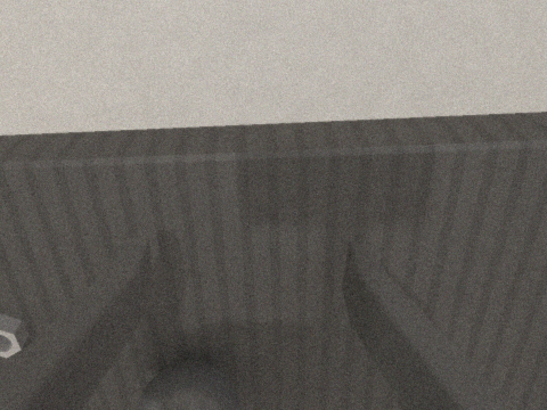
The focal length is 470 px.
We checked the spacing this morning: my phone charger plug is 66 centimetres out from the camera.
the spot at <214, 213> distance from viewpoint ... 17.5 centimetres
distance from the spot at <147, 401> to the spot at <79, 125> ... 106.7 centimetres
